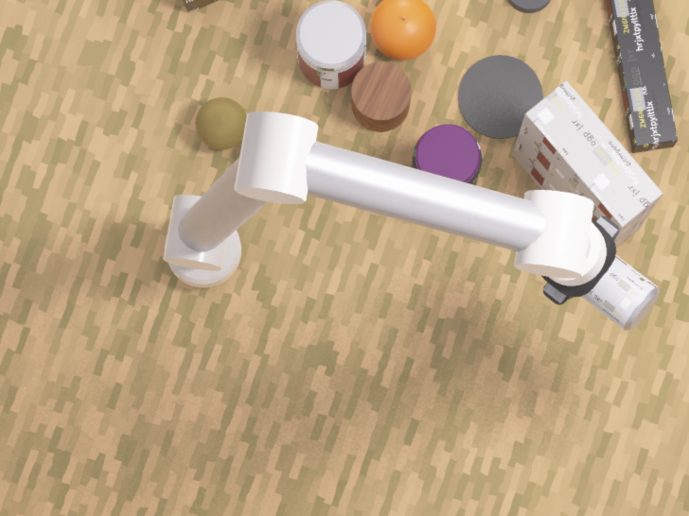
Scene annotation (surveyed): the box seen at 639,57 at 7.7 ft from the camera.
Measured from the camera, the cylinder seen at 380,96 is 7.6 ft away.
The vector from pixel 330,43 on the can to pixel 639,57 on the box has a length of 0.9 ft.
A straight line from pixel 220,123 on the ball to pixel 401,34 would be 0.6 ft long.
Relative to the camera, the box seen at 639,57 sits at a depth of 7.7 ft.
